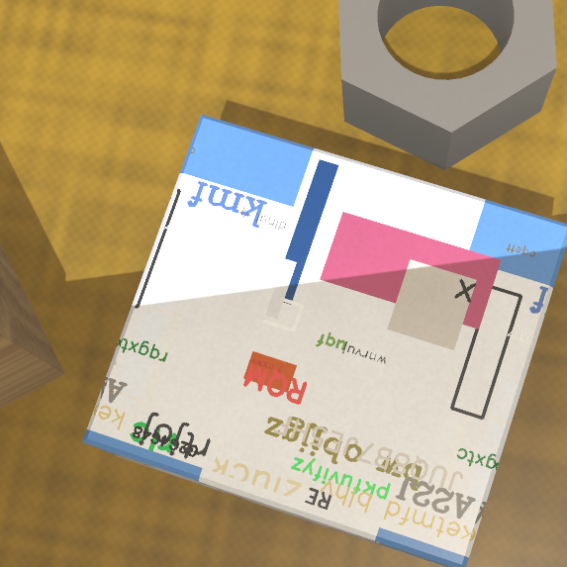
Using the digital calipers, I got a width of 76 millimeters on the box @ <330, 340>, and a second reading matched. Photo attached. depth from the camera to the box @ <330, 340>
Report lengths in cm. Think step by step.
True span = 7.6 cm, as given
Edge pixels: (140, 281), (517, 399)
Span in the image = √((517 - 140)² + (399 - 281)²) = 395 px
Focal length ≈ 1140 px
Distance from the camera = focal length · true span / span in the image = 1140 · 7.6 / 395 = 21.9 cm
